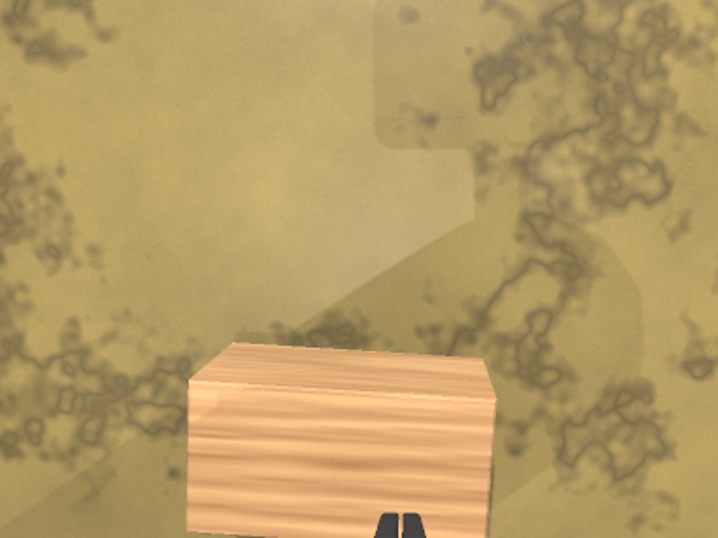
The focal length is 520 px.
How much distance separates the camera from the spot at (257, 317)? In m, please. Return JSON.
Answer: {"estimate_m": 0.185}
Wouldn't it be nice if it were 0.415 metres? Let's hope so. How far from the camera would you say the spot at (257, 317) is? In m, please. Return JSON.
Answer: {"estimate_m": 0.185}
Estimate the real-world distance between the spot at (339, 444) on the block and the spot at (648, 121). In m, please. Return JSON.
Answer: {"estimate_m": 0.138}
